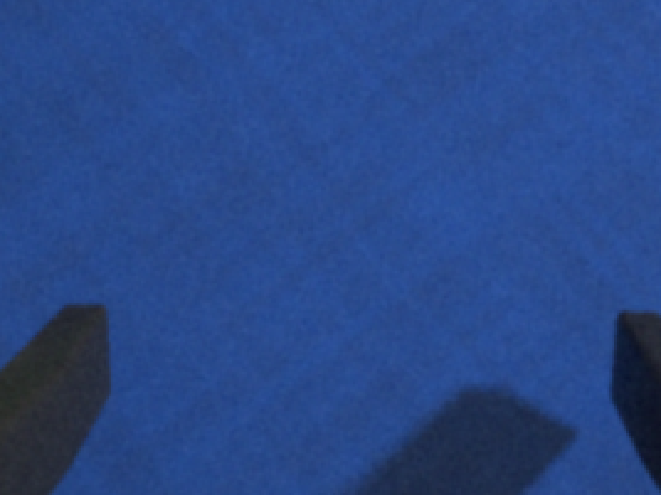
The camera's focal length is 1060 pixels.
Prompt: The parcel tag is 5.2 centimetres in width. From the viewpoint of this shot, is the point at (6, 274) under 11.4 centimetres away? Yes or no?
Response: no

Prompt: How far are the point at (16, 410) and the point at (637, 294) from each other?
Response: about 9 centimetres

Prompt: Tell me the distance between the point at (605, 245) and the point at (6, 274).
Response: about 9.1 centimetres

